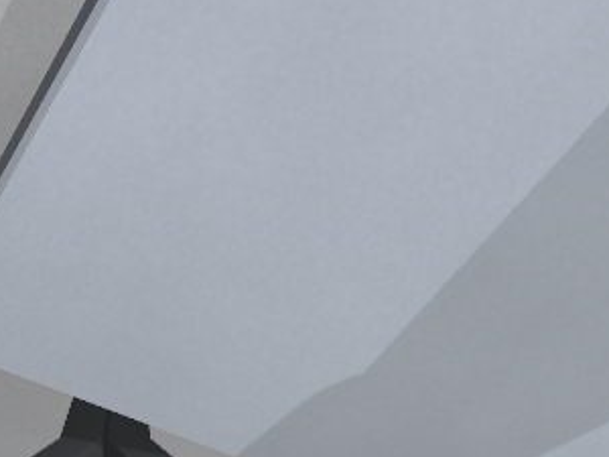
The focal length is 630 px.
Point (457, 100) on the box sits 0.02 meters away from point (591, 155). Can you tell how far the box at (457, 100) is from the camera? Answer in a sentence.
The depth is 0.078 meters.
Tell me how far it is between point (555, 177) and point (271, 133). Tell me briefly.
0.037 meters
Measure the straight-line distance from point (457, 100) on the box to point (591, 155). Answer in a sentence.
It comes to 0.02 meters.
